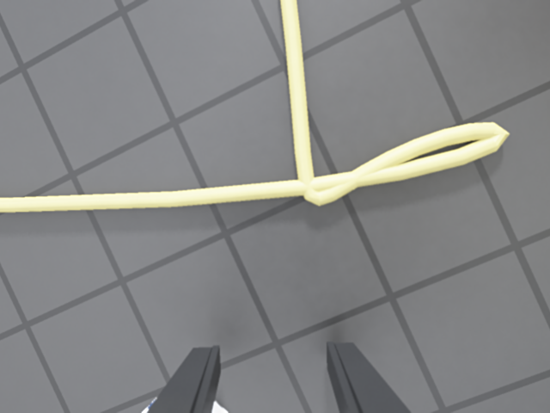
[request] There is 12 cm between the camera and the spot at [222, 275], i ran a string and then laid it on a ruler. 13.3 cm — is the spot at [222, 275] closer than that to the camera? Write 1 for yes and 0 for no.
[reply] 1
